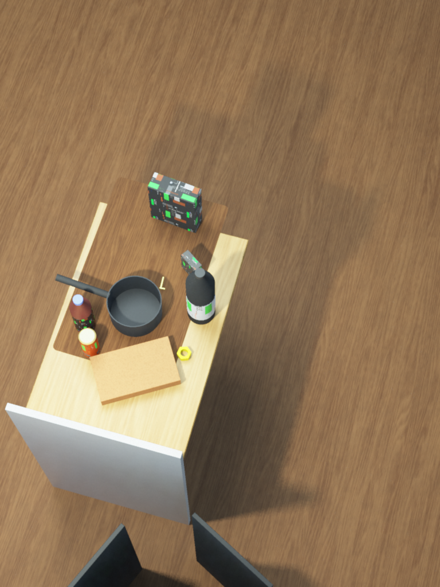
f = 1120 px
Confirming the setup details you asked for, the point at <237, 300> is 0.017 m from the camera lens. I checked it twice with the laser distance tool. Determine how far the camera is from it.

I think there's been a mix-up: it looks like 4.45 m, not 0.017 m.

